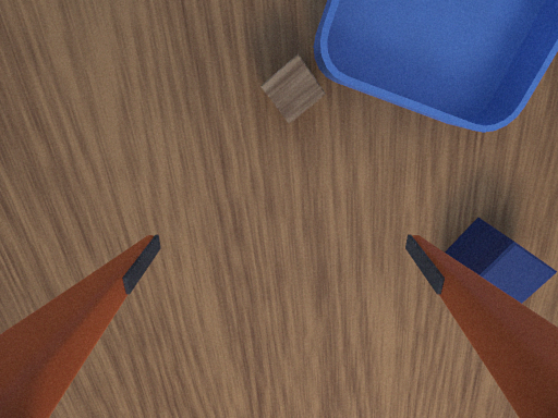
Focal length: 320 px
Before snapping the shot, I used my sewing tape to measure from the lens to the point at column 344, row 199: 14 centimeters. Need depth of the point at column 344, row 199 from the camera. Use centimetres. 14 centimeters.
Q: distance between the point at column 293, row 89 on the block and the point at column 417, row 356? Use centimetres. 15.4 centimeters.
